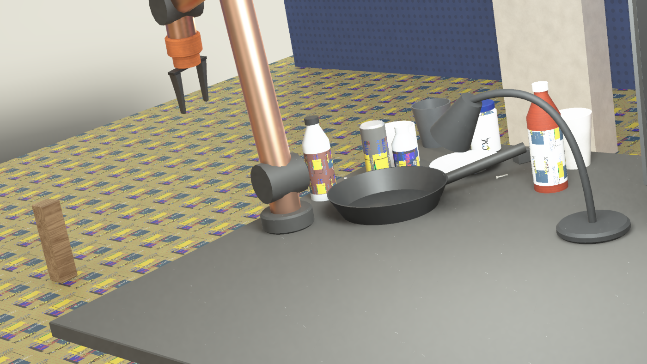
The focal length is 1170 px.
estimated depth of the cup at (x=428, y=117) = 2.61 metres
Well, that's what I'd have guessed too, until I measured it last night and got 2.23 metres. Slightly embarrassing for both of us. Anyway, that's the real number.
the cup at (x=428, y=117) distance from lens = 2.23 metres
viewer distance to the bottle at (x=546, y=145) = 1.88 metres
